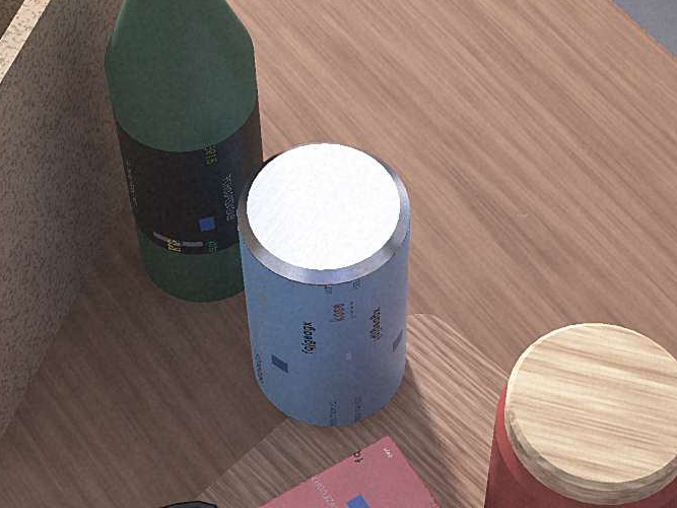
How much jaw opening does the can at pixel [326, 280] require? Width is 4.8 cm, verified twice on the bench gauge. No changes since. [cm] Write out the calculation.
Physical size = 4.8 cm (given)
So the width is 4.8 cm.
